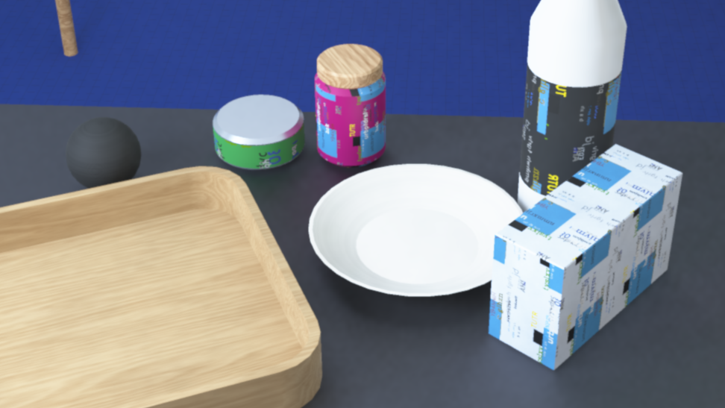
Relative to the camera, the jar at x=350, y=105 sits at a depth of 113.8 centimetres.
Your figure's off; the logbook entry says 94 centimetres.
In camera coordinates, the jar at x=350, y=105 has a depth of 94 centimetres.
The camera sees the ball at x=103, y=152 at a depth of 92.1 centimetres.
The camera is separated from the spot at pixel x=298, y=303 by 79.5 centimetres.
